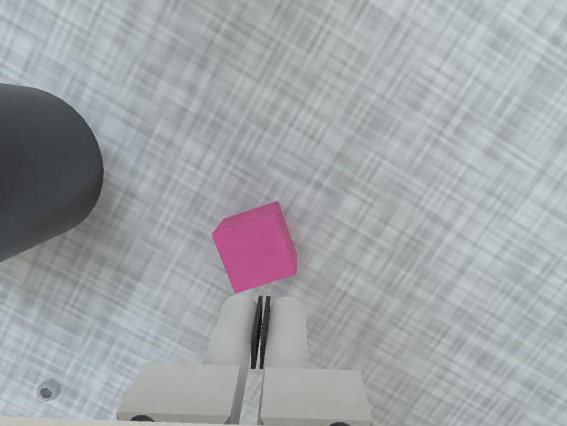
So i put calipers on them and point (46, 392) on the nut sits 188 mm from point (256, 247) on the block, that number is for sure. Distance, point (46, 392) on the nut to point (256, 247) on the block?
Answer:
188 mm.
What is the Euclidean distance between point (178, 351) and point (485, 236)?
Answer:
Approx. 210 mm.
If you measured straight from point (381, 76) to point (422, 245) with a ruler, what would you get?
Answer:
Approx. 105 mm.
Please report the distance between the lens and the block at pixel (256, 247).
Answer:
Approx. 206 mm.
